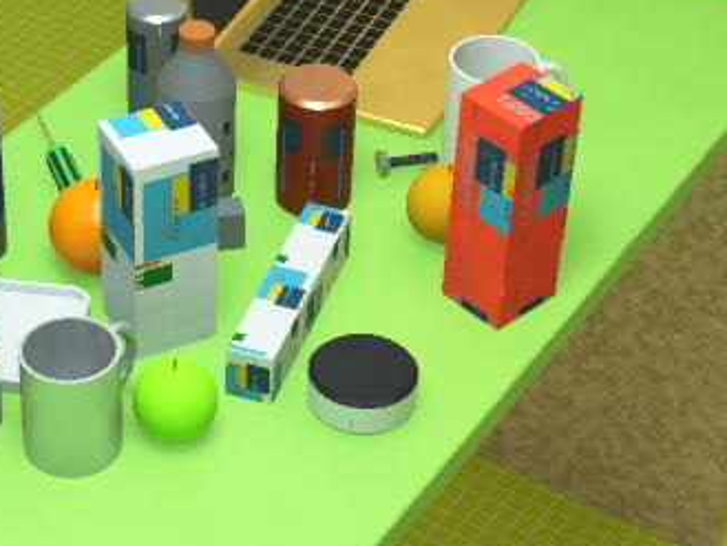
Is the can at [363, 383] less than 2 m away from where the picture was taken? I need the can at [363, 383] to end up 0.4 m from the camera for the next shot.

Yep.

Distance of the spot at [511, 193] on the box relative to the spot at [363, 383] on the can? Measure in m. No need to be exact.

About 0.2 m.

